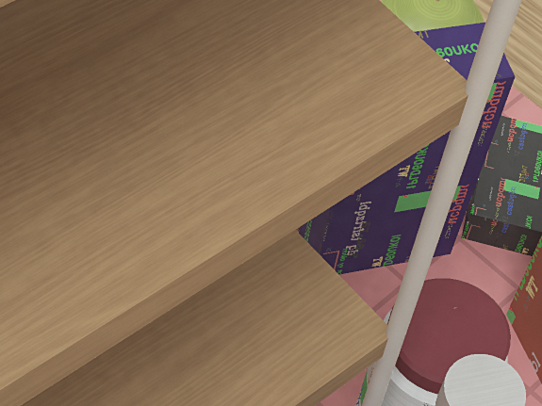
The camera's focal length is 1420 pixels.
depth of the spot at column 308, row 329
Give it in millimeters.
642 mm

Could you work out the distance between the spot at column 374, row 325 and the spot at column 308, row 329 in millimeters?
31 mm

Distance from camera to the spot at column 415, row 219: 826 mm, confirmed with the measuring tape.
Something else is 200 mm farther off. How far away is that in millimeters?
1026 mm

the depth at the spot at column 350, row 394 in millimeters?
808 mm

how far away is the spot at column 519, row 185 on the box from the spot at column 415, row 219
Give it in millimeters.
87 mm

